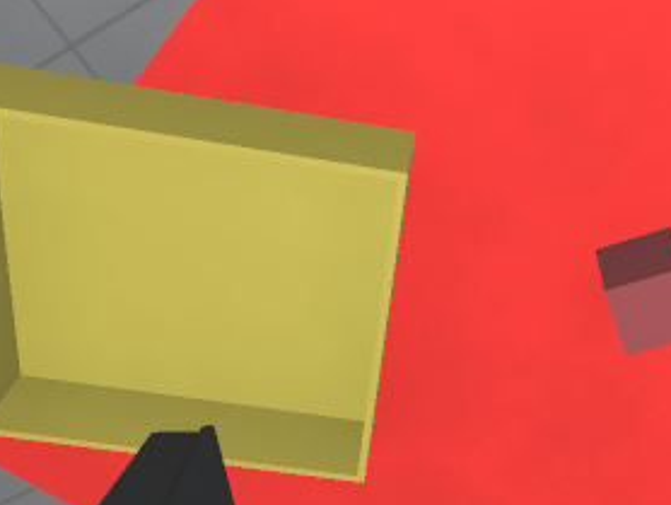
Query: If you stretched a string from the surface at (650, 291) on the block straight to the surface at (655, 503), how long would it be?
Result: 14 cm.
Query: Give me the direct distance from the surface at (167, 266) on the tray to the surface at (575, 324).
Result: 16.3 cm.
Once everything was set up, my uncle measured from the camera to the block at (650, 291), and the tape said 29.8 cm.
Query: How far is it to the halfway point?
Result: 14.9 cm.
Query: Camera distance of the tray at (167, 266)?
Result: 35.7 cm.
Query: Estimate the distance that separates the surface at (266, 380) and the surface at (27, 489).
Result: 13.6 cm.
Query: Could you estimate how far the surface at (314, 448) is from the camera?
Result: 36.6 cm.
